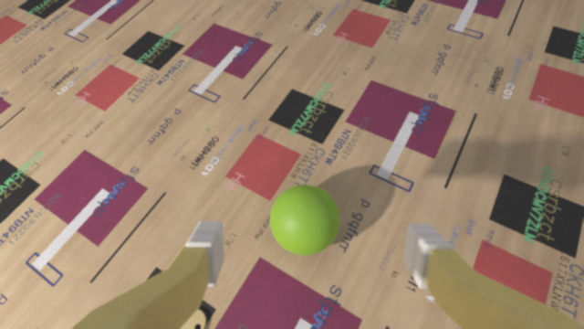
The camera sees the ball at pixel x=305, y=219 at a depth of 178 mm.
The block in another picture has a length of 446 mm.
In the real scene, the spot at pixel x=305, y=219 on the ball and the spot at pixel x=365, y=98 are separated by 137 mm, point to point.
